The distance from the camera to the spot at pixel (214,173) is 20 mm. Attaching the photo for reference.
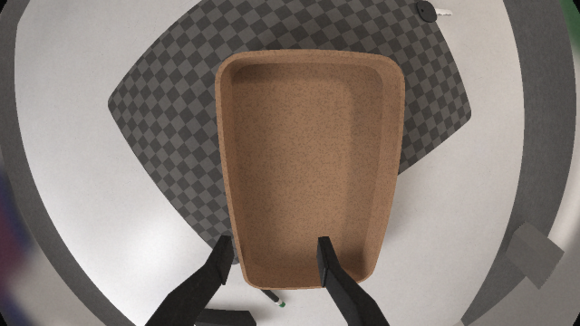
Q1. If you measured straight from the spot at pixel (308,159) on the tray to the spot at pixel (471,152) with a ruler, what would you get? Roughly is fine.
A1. about 23 centimetres

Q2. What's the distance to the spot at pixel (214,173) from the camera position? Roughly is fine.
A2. Roughly 20 centimetres. The 20 mm figure must have the wrong number or unit.

